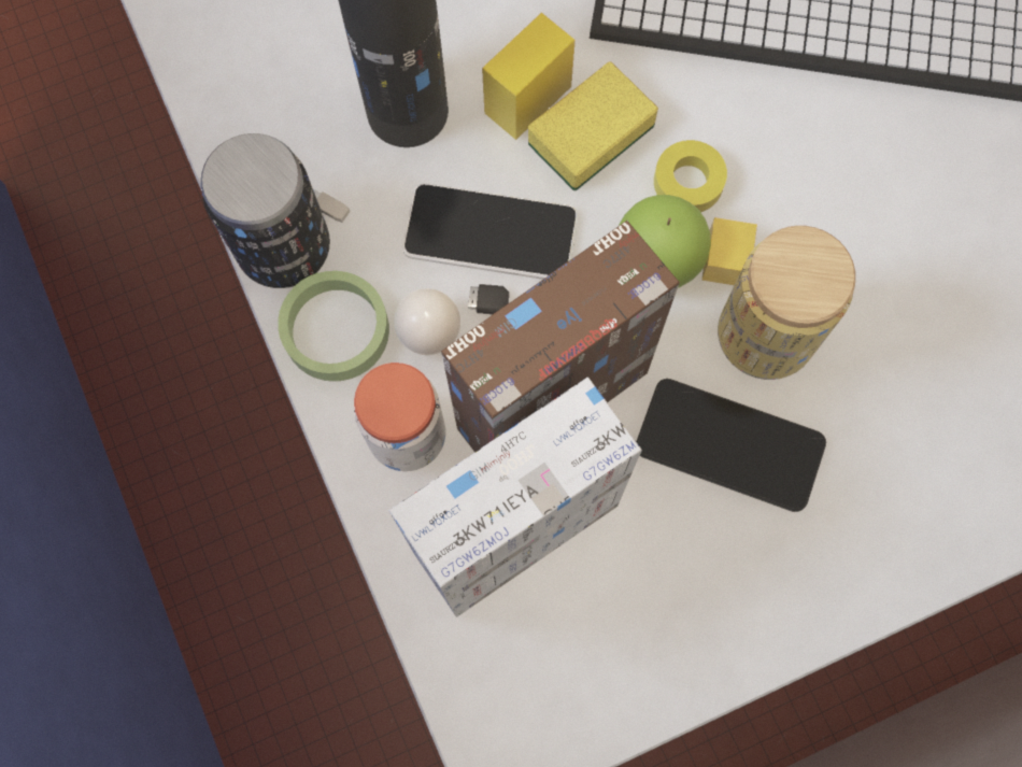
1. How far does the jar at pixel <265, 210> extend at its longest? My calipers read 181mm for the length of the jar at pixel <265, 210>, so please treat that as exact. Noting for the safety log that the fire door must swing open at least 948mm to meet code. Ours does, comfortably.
181mm
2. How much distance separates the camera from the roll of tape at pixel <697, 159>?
about 1385mm
